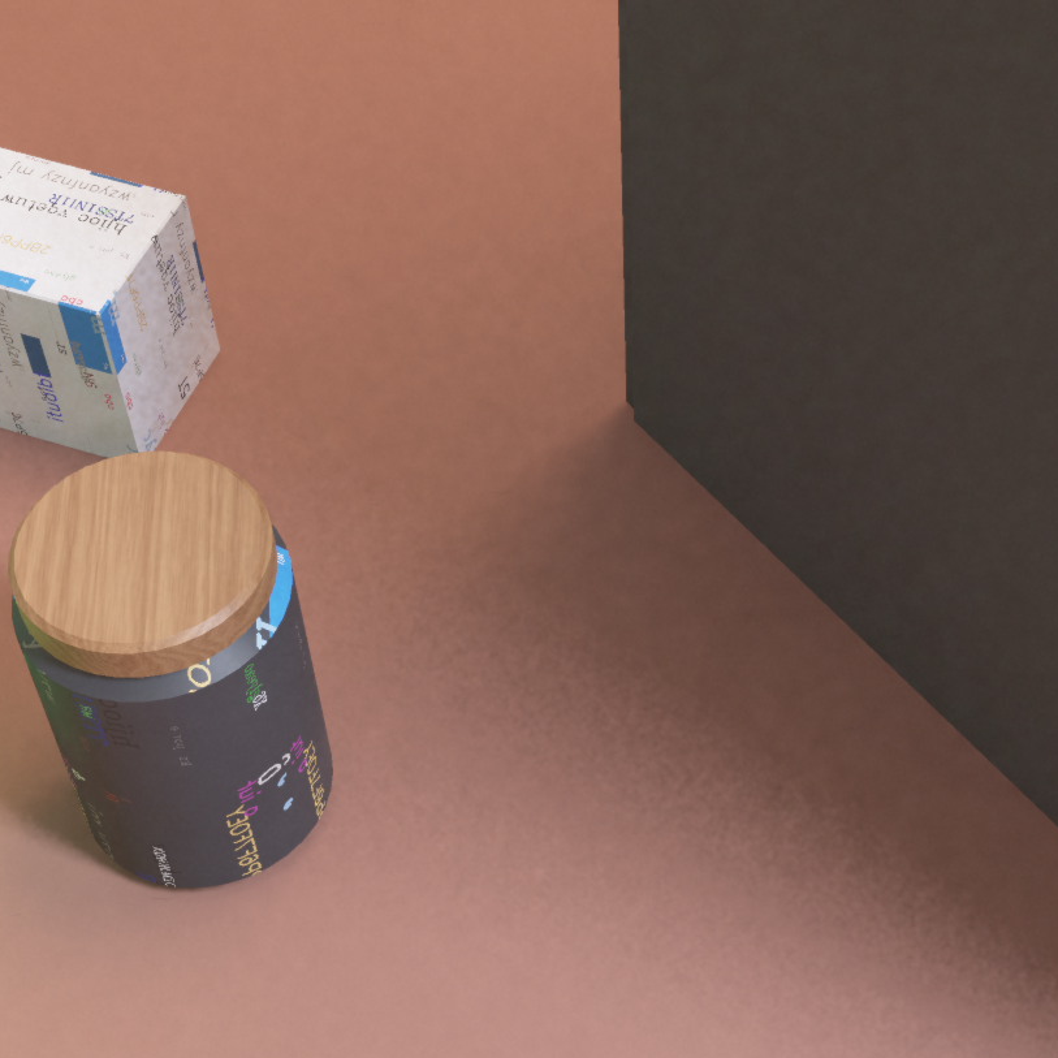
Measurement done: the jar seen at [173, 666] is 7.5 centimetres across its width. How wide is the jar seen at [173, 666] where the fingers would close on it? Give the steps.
True span ≈ 7.5 cm (as stated)
Answer: 7.5 cm
